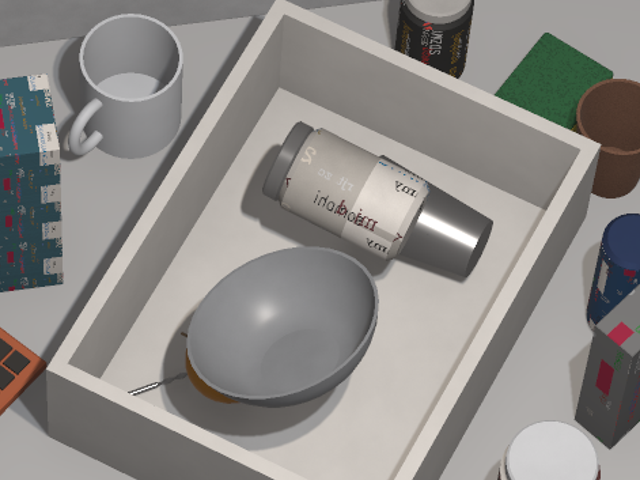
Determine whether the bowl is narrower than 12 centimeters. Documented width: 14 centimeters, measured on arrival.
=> no
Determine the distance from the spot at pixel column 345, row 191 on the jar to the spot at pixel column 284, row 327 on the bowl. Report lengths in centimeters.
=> 11 centimeters
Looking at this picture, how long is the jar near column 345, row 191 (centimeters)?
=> 11 centimeters
